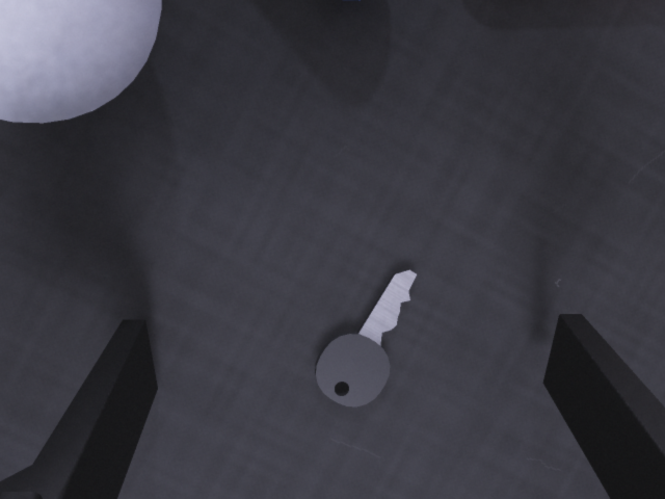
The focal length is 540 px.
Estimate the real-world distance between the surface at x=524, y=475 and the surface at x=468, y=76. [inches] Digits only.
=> 4.4
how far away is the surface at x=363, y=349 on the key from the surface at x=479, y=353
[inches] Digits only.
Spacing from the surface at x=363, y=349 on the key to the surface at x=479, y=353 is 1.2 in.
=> 1.2
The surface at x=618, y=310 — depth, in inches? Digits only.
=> 5.5
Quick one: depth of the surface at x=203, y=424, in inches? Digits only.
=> 5.1
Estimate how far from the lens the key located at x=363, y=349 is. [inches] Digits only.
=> 5.1
